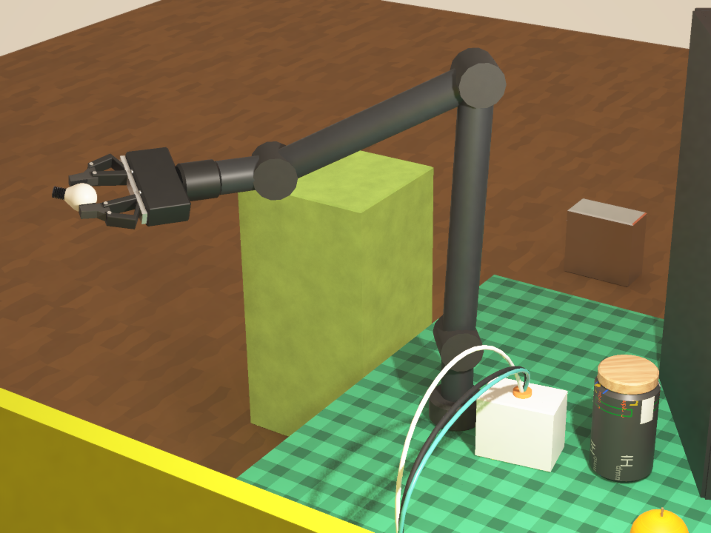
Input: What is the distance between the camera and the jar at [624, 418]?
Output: Roughly 1.54 metres.
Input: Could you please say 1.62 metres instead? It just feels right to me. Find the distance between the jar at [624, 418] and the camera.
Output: Roughly 1.54 metres.
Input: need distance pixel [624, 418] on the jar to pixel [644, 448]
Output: Roughly 0.05 metres.
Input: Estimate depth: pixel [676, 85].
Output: Roughly 5.78 metres.
